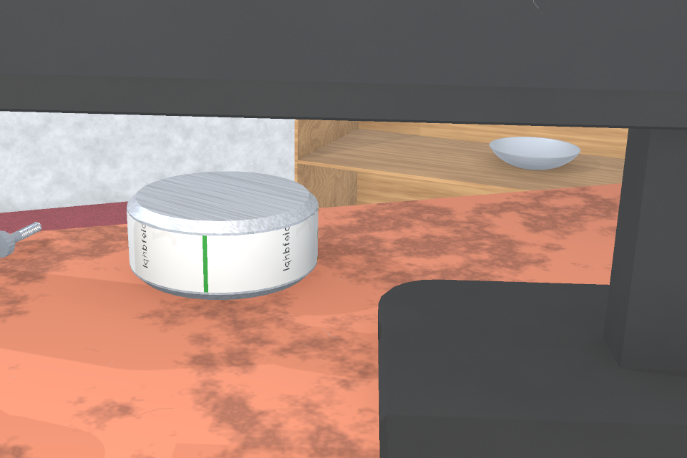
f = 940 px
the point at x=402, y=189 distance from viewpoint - 1.8 m
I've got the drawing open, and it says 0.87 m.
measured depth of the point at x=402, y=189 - 0.87 m
